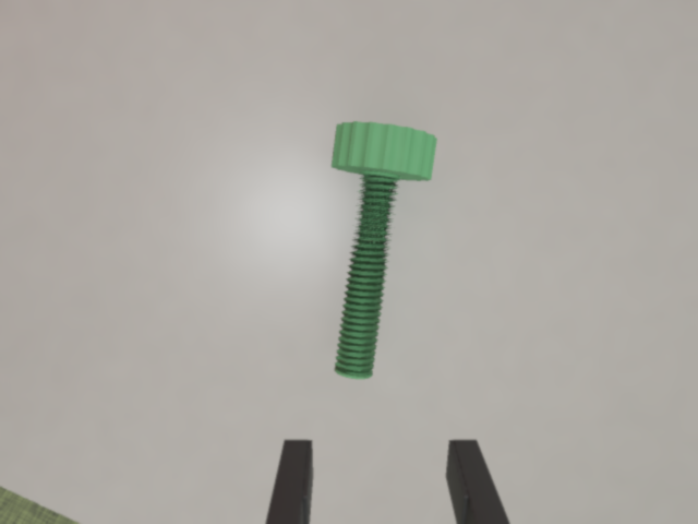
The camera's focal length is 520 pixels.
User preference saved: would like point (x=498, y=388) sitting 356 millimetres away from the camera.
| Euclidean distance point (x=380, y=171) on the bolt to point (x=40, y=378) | 195 millimetres. |
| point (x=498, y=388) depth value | 294 millimetres. |
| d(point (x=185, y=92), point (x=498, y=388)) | 229 millimetres. |
